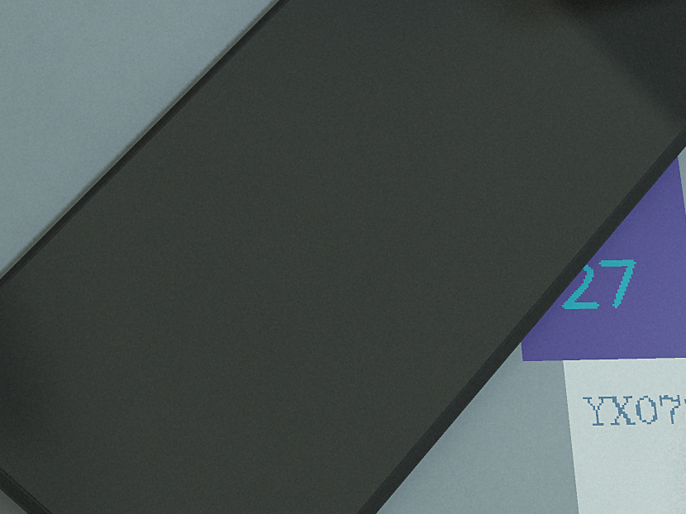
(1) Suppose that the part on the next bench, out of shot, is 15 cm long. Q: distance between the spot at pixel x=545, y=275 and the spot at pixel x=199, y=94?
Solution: Approximately 7 cm
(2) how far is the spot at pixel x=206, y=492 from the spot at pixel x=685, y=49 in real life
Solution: Approximately 12 cm
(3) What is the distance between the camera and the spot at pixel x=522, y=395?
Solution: Approximately 28 cm
